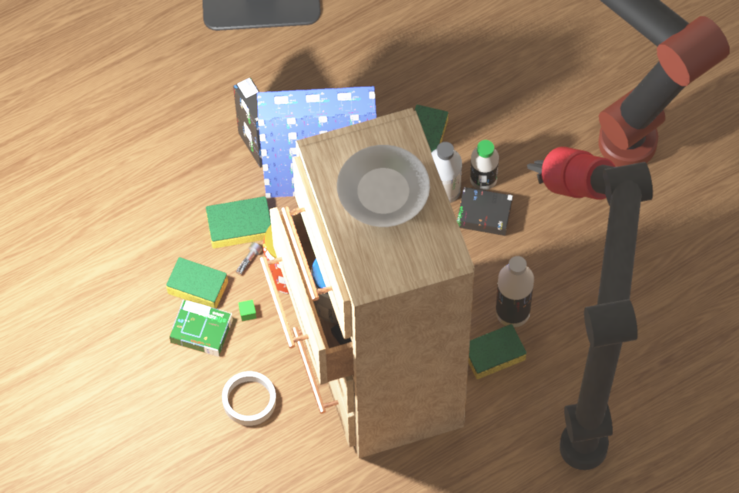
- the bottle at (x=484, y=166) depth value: 4.44 meters.
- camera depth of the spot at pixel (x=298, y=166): 3.86 meters.
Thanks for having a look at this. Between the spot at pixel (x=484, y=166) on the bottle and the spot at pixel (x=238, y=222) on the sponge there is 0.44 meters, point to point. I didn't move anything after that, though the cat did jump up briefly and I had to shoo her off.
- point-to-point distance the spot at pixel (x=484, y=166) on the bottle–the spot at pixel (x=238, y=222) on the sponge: 0.44 meters.
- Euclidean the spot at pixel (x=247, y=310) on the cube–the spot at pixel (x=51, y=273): 0.36 meters.
